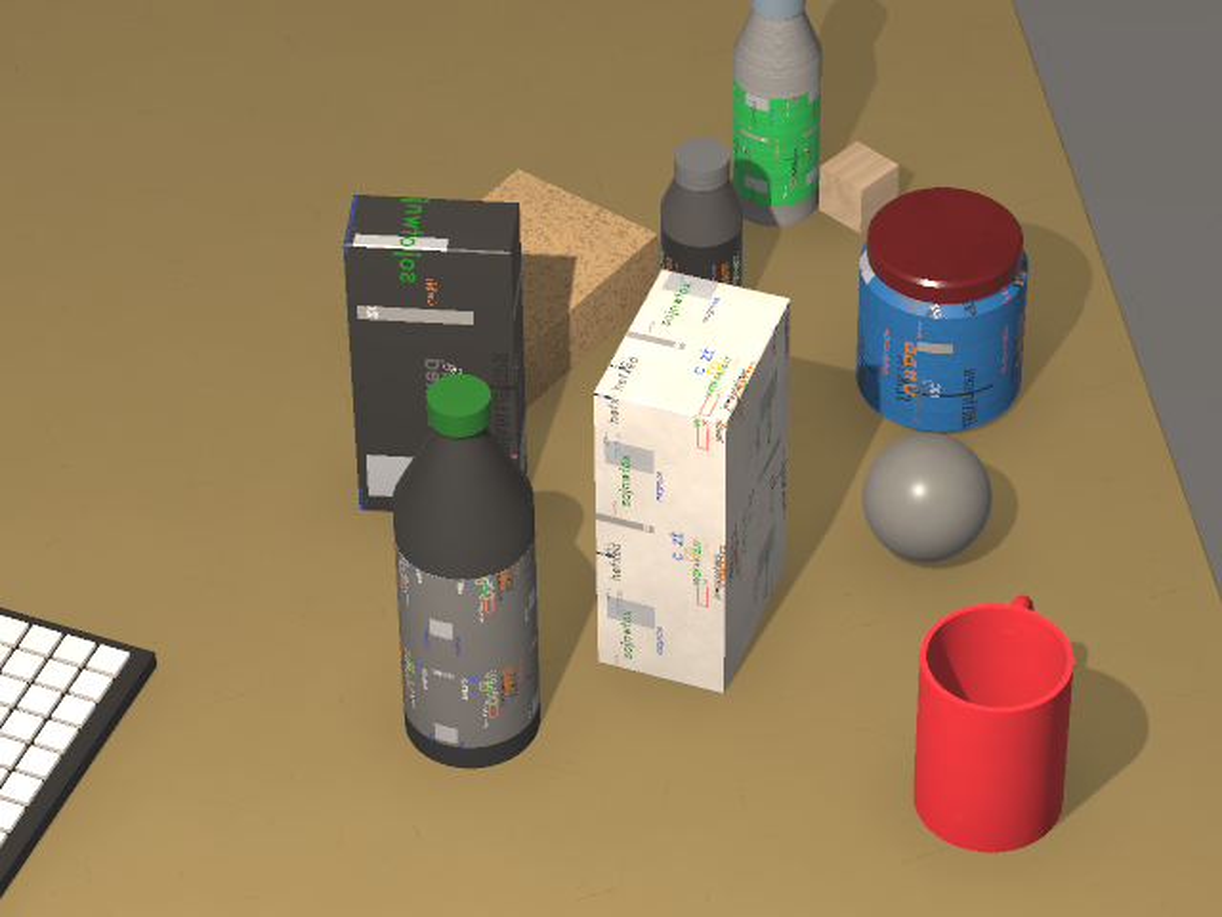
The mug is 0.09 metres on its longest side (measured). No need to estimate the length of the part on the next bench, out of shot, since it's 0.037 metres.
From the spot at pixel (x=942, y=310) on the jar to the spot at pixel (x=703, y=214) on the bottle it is 0.11 metres.
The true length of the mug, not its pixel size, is 0.09 metres.
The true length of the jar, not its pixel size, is 0.1 metres.
